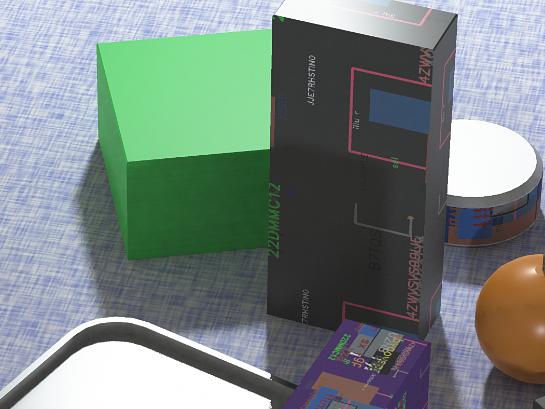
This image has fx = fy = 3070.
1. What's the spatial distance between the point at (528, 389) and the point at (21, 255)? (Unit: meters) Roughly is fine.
0.3 m.
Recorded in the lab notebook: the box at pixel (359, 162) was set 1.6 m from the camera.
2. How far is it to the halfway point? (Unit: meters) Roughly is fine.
0.8 m.
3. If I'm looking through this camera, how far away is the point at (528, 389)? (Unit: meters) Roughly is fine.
1.6 m.
